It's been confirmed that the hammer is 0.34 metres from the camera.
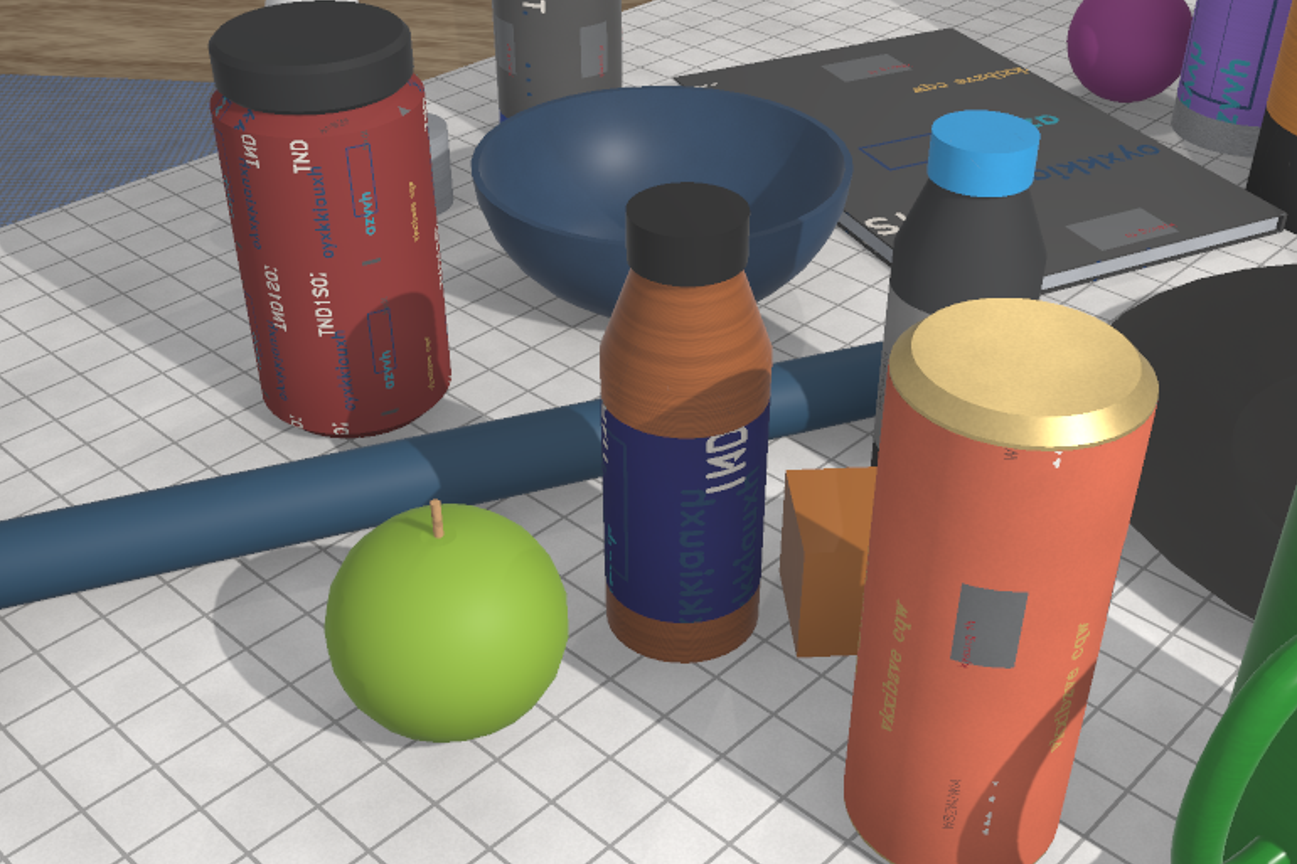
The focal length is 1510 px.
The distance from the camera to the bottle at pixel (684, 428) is 0.29 metres.
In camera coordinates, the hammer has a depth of 0.34 metres.
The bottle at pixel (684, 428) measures 0.033 metres across.
